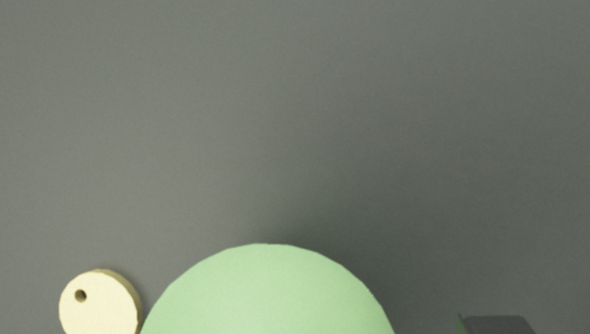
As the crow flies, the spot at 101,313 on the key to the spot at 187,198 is 0.039 m.
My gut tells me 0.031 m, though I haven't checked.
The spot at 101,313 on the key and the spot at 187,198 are 0.039 m apart.
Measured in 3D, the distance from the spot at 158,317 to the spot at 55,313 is 0.069 m.
